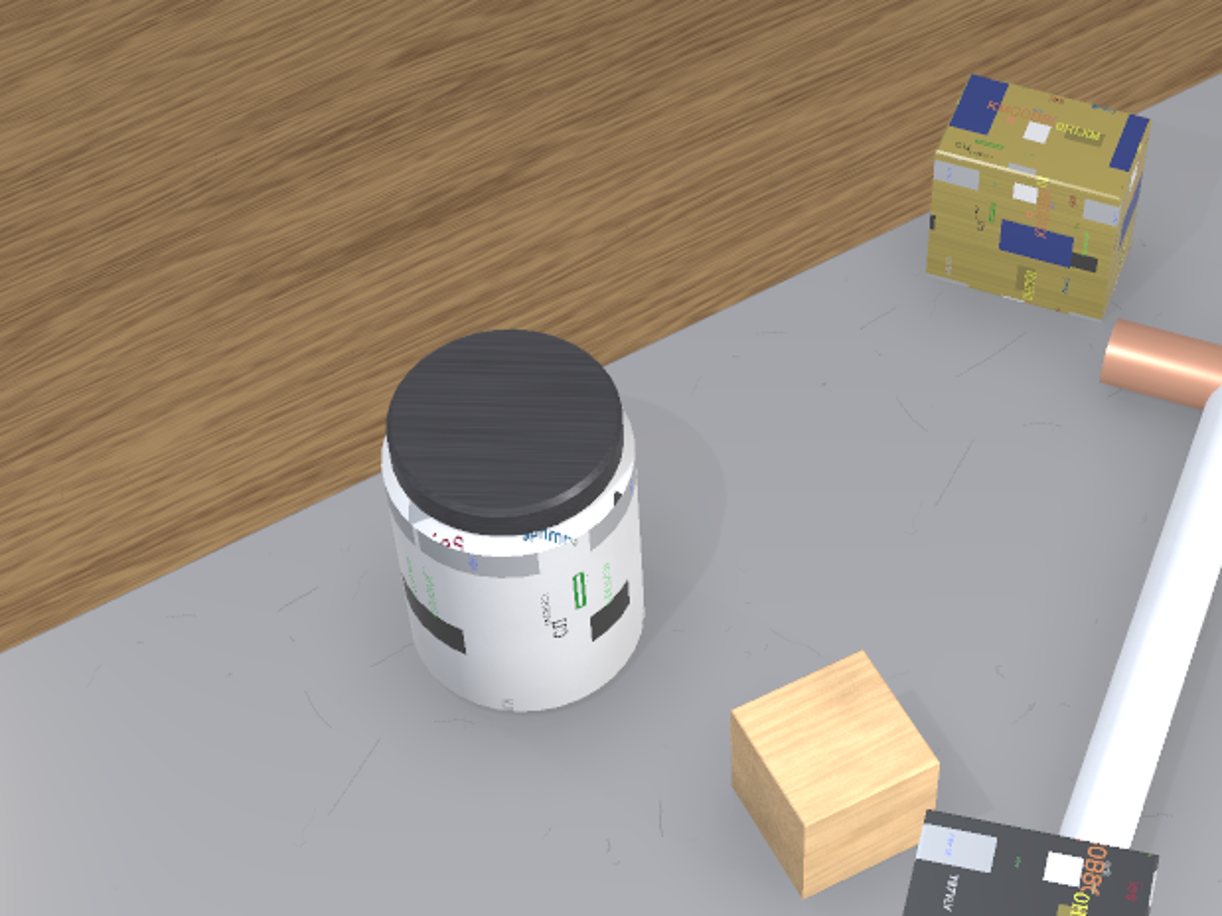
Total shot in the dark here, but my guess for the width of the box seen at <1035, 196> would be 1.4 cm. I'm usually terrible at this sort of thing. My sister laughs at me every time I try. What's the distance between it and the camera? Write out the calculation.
Real span ≈ 8.1 cm
Opposite edges: (934, 172), (1133, 223)
Apparent span = √((1133 − 934)² + (223 − 172)²) = 205 px
Focal length ≈ 2810 px
Depth = focal length × real span / apparent span = 2810 × 8.1 / 205 = 111.0 cm
